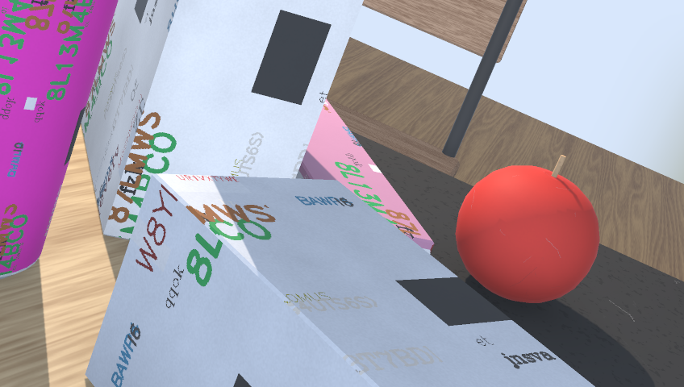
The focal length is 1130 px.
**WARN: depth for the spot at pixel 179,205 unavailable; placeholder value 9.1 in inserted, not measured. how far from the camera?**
12 in

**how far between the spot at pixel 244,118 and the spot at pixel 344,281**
5.5 in

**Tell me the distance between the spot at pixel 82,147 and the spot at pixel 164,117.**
3.8 in

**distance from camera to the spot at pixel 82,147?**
19.4 in

